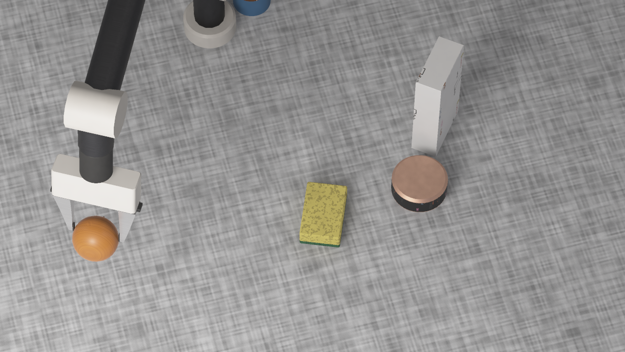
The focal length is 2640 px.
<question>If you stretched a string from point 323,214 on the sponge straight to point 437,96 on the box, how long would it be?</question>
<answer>About 0.25 metres.</answer>
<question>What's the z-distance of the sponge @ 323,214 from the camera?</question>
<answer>About 3.95 metres.</answer>
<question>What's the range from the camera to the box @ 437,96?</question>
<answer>About 3.9 metres.</answer>
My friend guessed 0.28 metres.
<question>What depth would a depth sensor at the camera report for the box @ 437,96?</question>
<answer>About 3.9 metres.</answer>
